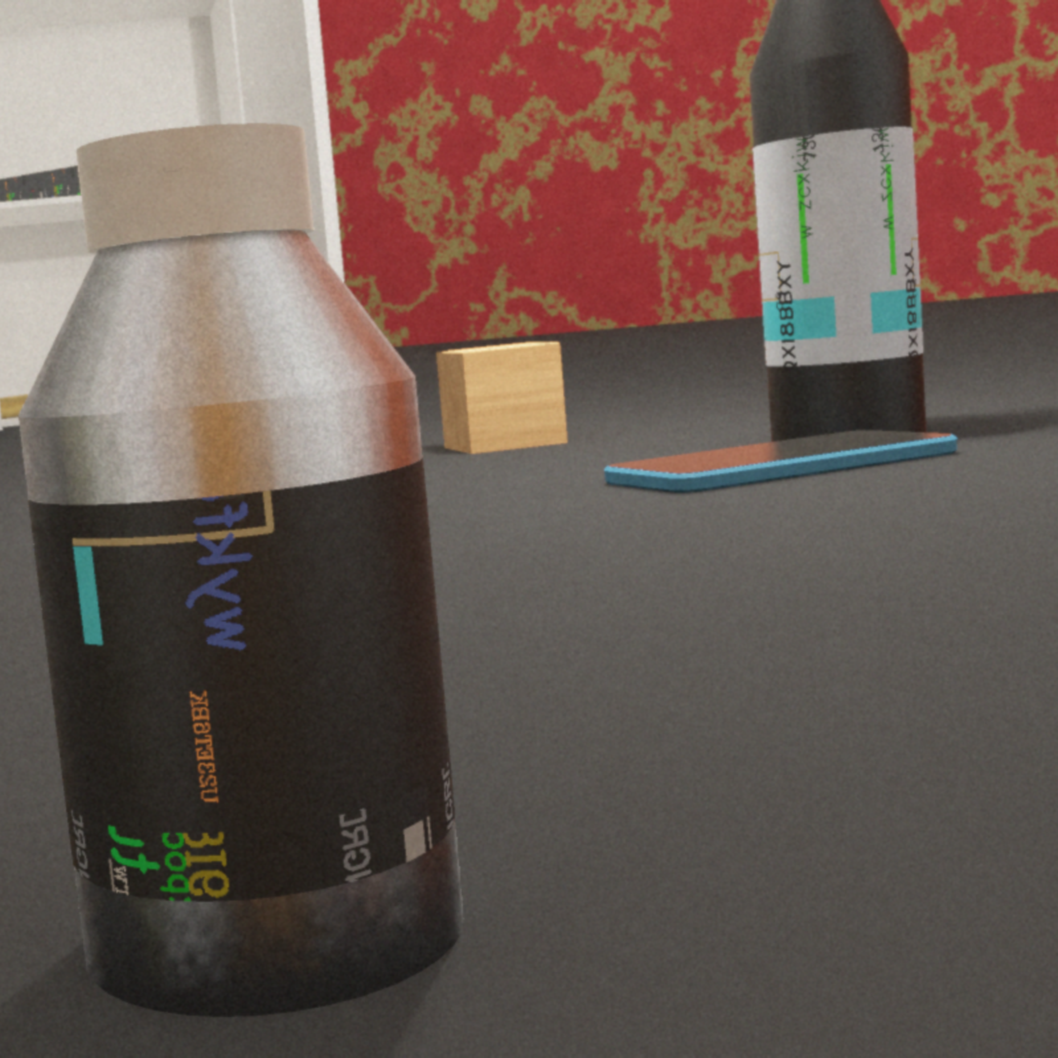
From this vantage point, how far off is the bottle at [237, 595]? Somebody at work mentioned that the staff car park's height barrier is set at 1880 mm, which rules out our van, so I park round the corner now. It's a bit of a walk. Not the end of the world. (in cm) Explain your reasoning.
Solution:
Actual span ≈ 10.9 cm
Edges: (188, 127), (281, 1011)
Span in pixels = sqrt((281 - 188)^2 + (1011 - 127)^2) = 889 px
Focal length ≈ 1560 px
Distance from the camera = focal length * actual span / span in pixels = 1560 * 10.9 / 889 = 19.1 cm
